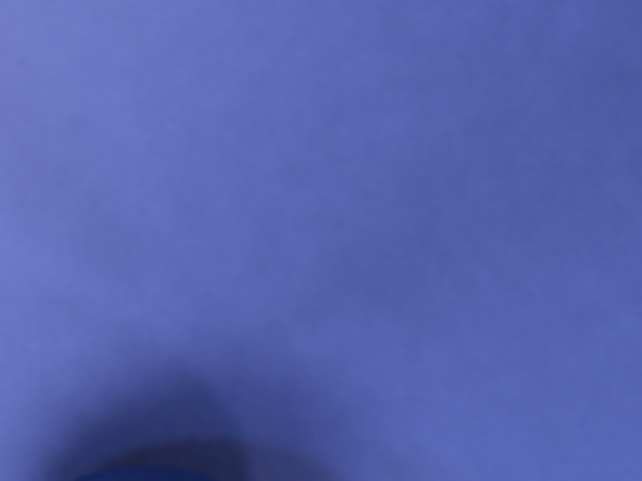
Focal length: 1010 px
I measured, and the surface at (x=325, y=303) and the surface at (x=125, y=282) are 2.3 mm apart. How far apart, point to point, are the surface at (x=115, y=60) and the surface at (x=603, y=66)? Approx. 4.9 cm
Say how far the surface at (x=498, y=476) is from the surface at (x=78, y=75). Approx. 7.4 cm
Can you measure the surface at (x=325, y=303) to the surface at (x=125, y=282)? It looks closer to 2.3 cm, so I'd double-check that 2.3 mm.
